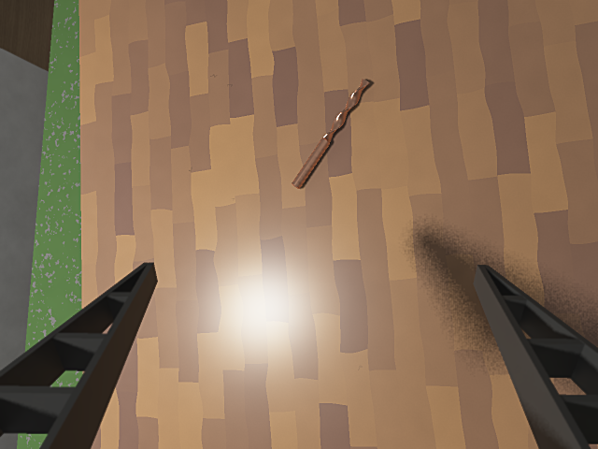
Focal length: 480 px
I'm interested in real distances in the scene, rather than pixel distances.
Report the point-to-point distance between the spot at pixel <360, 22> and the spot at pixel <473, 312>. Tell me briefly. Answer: Close to 18.2 cm.
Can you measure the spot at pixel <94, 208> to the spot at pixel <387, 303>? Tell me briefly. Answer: Straight line: 21.5 cm.
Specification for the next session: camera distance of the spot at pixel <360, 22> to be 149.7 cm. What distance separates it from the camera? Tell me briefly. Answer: 29 cm or so.
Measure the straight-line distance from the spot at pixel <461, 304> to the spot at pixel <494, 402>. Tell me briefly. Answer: Somewhere around 5.2 cm.
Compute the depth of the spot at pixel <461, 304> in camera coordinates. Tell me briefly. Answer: Roughly 25.6 cm from the viewpoint.
